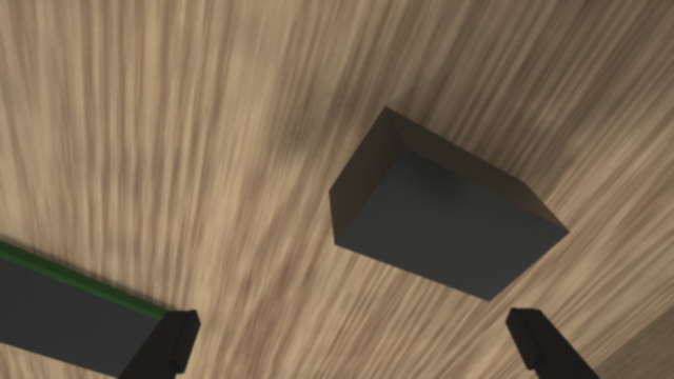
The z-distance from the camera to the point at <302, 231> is 18.9 centimetres.
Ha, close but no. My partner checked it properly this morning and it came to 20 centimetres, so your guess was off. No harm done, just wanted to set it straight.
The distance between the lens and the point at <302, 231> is 20 centimetres.
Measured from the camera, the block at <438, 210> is 14.7 centimetres away.
